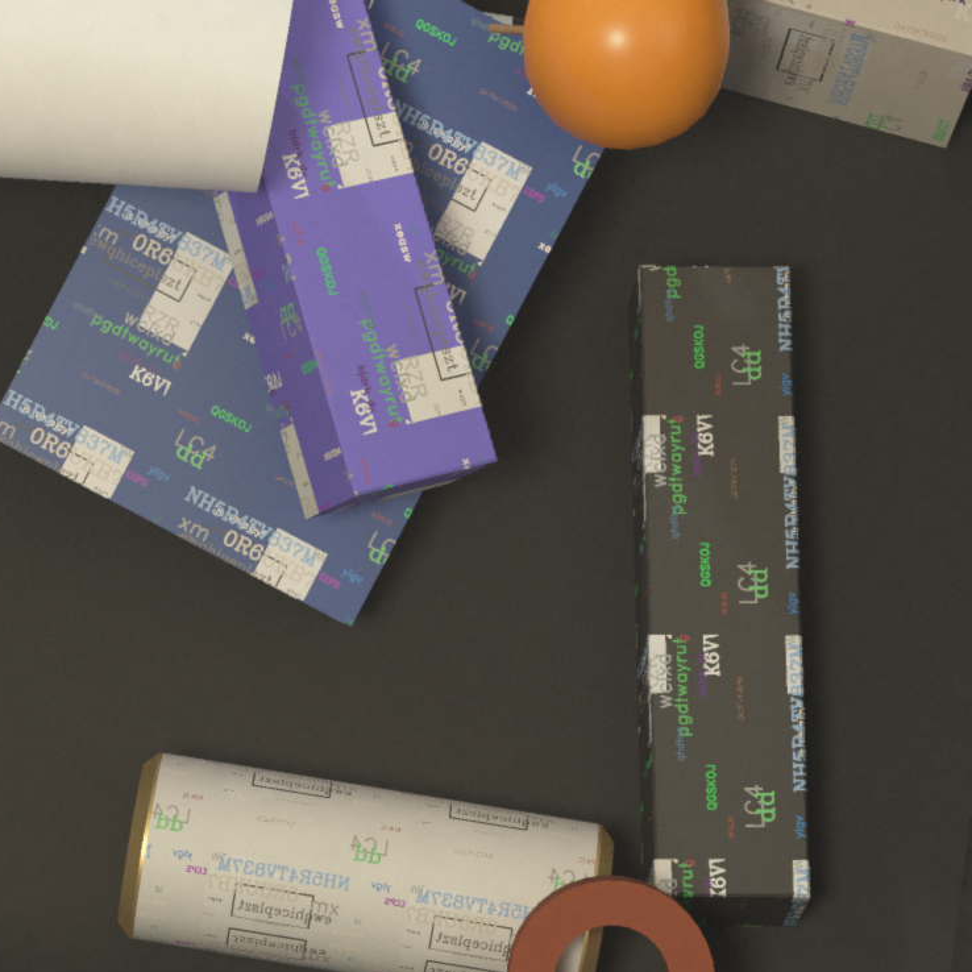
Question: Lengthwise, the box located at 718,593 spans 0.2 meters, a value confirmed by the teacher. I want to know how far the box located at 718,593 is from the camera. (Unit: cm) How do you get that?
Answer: Actual span ≈ 20.0 cm, as given
Opposite edges: (710, 266), (726, 924)
Span in pixels = √((726 − 710)² + (924 − 266)²) = 658 px
Focal length ≈ 5820 px
Depth = focal length × actual span / span in pixels = 5820 × 20.0 / 658 = 176.9 cm
